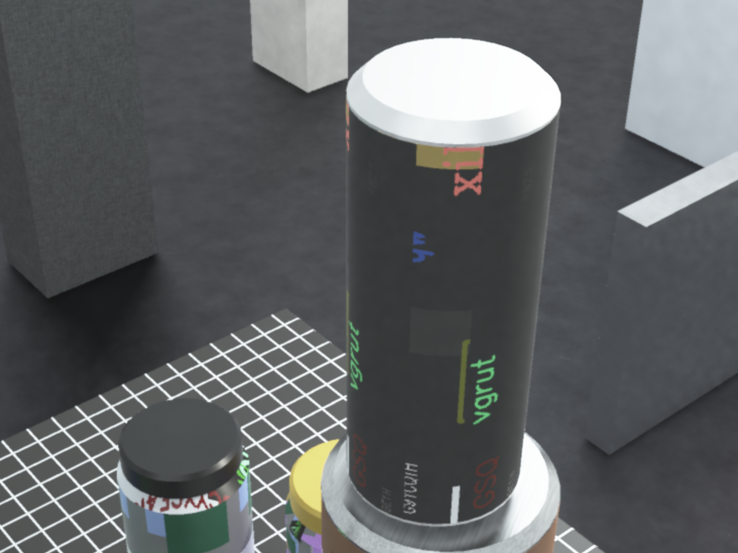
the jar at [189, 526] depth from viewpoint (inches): 23.1
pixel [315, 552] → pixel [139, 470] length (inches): 3.7
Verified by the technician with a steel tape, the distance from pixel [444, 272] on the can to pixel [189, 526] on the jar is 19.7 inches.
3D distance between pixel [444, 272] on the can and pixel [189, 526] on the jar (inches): 19.7
